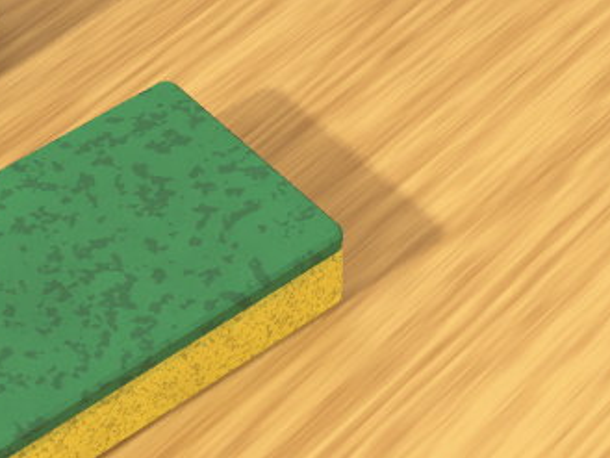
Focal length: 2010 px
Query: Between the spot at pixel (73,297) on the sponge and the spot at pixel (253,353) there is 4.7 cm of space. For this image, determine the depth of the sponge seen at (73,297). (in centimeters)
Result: Roughly 46.3 cm.
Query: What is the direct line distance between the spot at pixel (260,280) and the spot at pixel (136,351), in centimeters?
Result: Roughly 3.5 cm.
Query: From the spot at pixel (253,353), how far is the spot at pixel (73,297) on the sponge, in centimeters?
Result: 4.7 cm.
